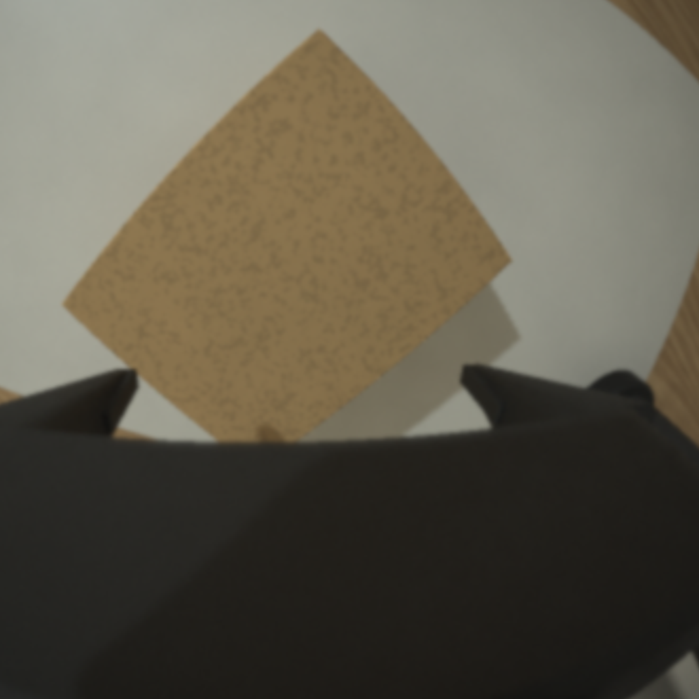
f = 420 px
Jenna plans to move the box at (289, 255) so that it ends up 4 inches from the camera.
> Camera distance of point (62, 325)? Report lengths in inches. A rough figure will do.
7 inches
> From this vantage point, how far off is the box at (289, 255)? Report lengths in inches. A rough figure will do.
5 inches
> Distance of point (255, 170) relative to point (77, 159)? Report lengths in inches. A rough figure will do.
4 inches
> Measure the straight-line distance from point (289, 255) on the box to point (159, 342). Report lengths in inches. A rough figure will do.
2 inches
